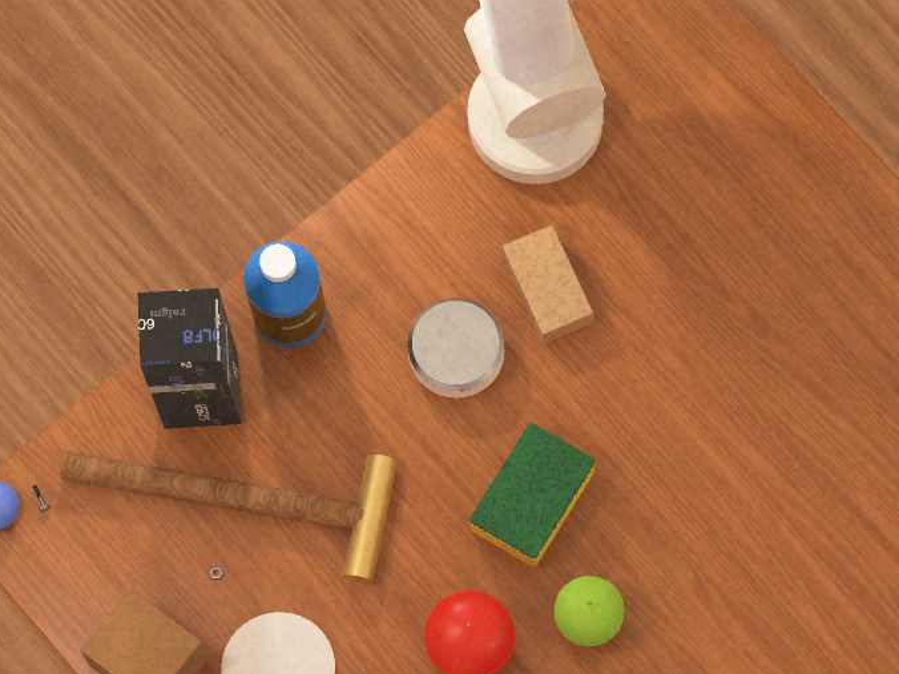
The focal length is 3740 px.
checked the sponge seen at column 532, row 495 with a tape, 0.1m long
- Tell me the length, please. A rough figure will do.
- 0.1m
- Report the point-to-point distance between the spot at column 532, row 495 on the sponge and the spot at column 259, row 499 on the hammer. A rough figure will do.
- 0.2m
